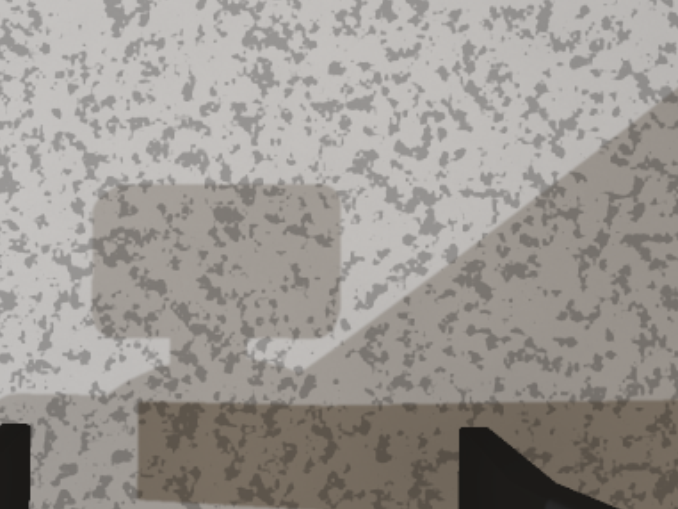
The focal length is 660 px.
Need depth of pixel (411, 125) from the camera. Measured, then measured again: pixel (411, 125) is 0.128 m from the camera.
0.128 m
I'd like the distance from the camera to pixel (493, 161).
~0.13 m
